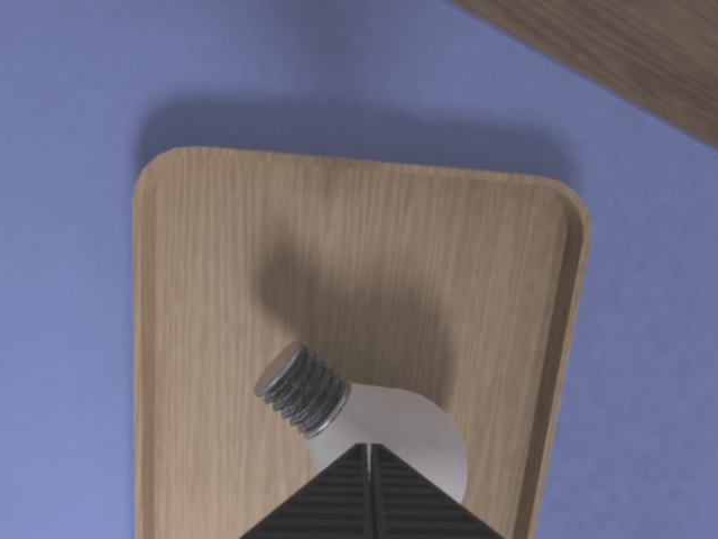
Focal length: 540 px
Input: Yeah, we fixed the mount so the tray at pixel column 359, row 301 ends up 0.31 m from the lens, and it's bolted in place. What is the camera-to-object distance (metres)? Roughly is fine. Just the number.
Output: 0.31
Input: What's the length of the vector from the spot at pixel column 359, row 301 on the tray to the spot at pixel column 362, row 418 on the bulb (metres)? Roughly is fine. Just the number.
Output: 0.07
